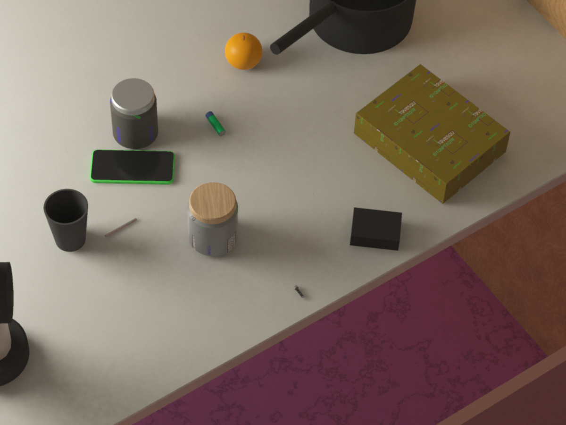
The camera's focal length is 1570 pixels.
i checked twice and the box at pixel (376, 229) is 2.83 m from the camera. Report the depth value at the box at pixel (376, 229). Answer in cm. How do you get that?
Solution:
Distance from the camera = 283.0 cm (from the question)
No estimate is needed, so the answer is 283.0 cm.
